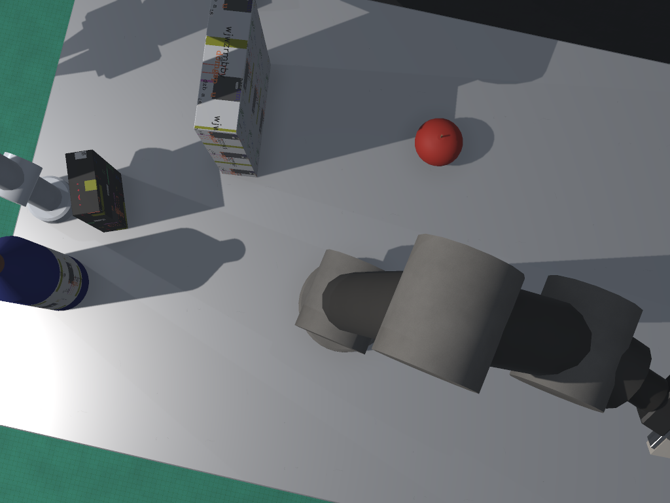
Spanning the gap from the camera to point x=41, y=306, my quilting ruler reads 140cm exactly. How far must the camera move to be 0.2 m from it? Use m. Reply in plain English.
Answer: It works out to 1.2 m.
